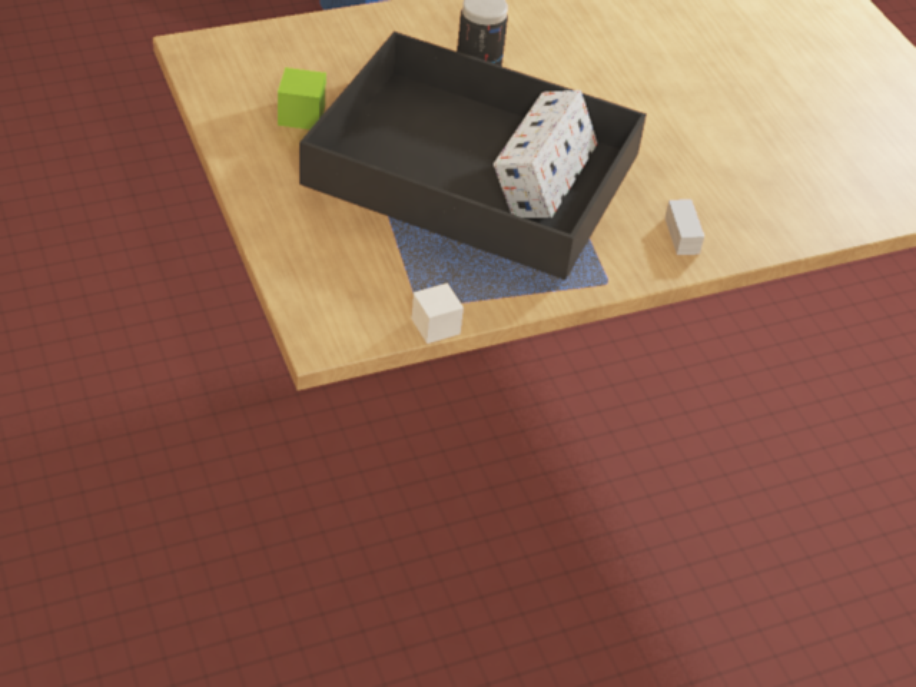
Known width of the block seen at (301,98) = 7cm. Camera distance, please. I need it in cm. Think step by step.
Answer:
Physical size = 7.0 cm (from the question)
Edges: (278, 96), (324, 101)
Apparent size = √((324 − 278)² + (101 − 96)²) = 46 px
Focal length ≈ 1530 px
Depth = focal length × physical size / apparent size = 1530 × 7.0 / 46 = 232.8 cm
